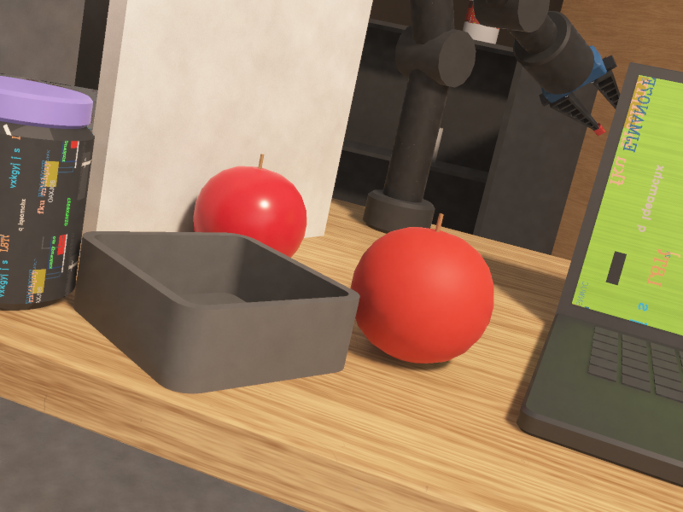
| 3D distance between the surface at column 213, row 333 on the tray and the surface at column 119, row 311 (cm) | 6.2 |
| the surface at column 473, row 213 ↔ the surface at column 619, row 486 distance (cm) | 181.1 |
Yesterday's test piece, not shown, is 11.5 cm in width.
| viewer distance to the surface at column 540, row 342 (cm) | 53.1 |
